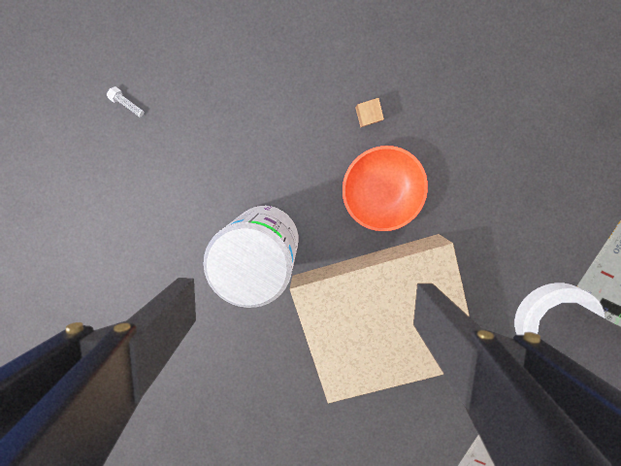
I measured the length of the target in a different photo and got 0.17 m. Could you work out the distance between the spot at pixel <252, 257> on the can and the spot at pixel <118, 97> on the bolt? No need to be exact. ~0.23 m
